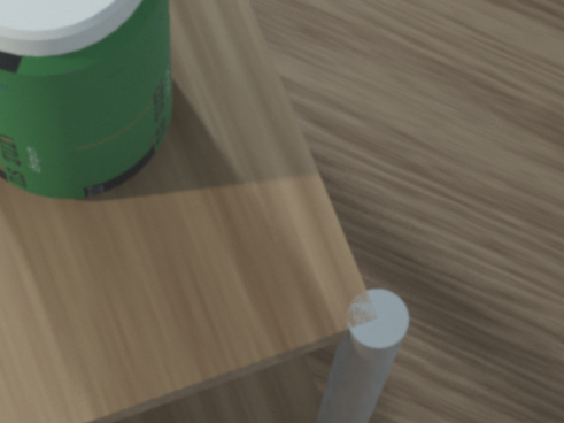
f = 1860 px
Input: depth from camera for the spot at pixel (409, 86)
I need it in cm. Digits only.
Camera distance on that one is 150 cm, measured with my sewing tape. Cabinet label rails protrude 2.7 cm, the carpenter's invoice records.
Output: 150
